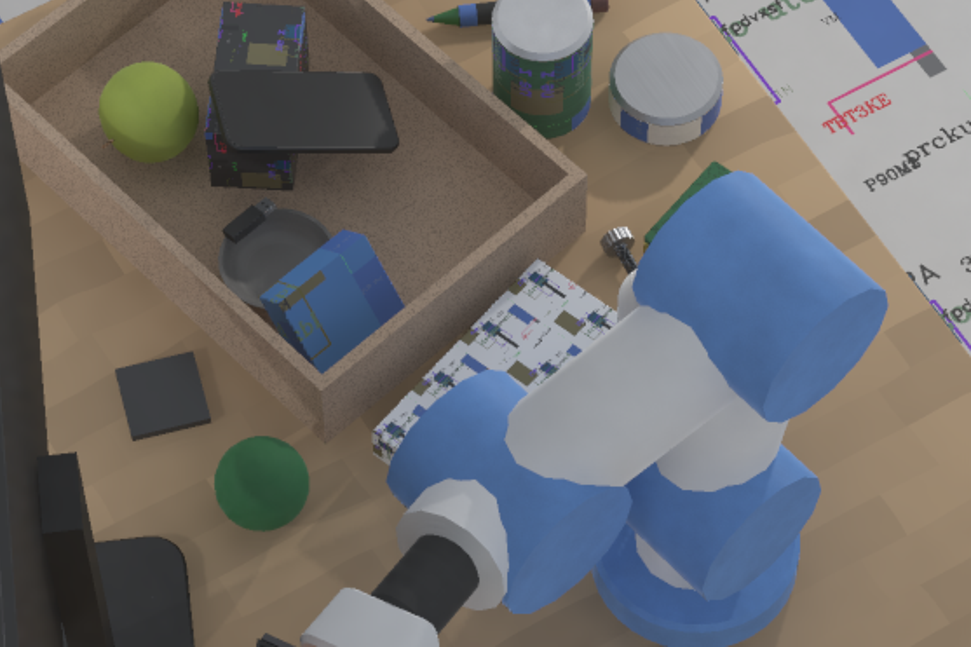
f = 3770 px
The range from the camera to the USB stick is 275 centimeters.
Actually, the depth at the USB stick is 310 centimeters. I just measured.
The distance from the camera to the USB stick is 310 centimeters.
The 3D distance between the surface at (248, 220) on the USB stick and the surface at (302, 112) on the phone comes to 10 centimeters.
